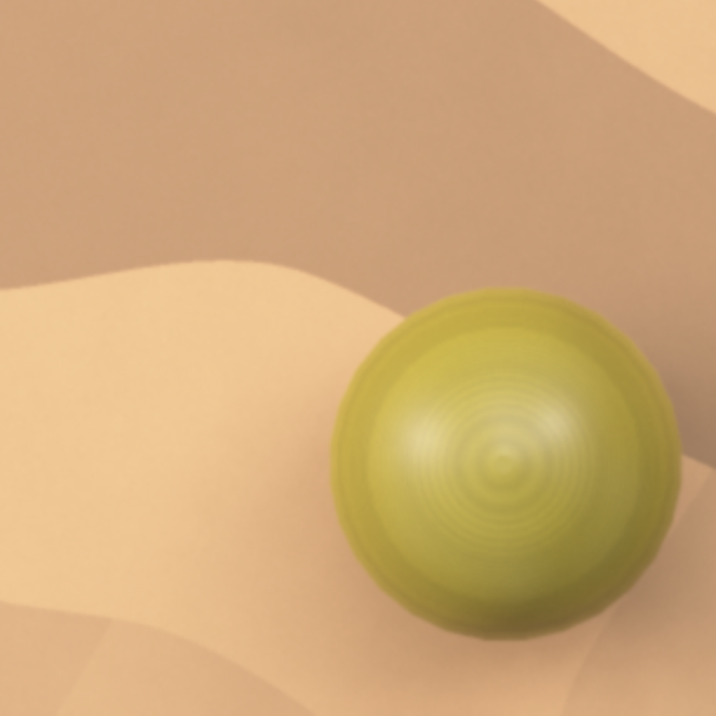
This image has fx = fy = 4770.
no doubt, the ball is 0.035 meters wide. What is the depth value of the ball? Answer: 0.467 meters
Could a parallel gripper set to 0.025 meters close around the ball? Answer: no
